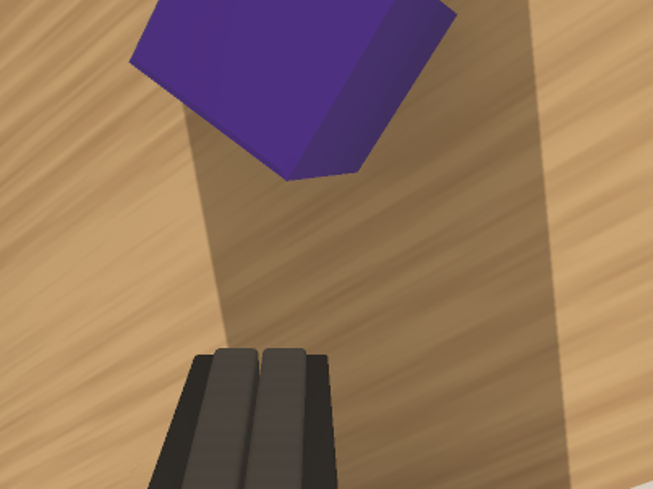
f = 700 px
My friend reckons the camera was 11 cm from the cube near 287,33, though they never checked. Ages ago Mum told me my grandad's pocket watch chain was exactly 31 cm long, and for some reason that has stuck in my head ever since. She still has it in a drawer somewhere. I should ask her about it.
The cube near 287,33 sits 12 cm from the camera.
